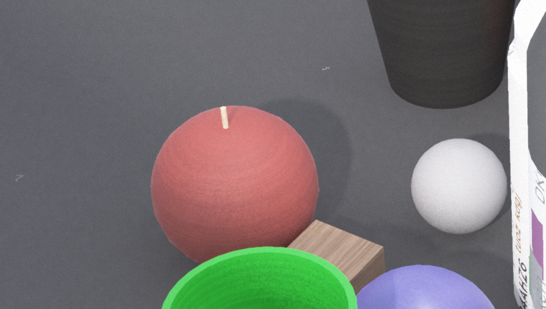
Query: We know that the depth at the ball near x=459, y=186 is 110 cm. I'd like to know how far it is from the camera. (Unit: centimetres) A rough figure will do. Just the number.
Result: 110
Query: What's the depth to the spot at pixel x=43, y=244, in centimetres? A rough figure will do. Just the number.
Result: 117
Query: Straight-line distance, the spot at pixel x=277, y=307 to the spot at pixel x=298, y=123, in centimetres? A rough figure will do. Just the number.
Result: 31
